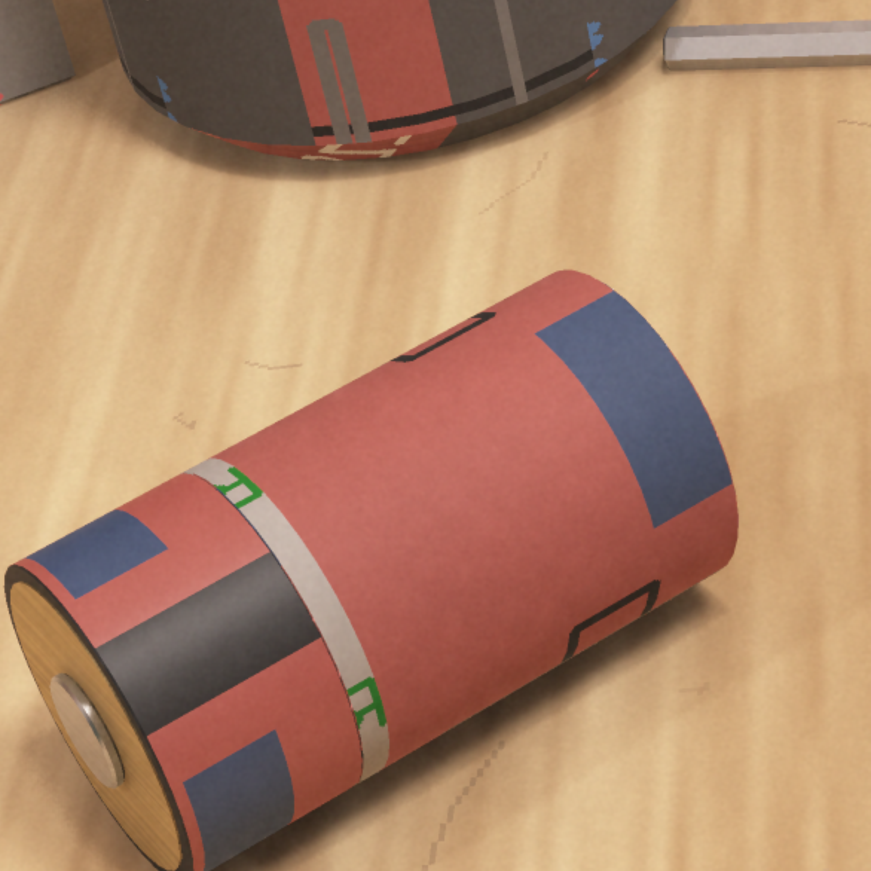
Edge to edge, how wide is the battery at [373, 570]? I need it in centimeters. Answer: Approximately 3.2 centimeters.
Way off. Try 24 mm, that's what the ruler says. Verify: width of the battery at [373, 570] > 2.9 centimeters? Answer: Nope.
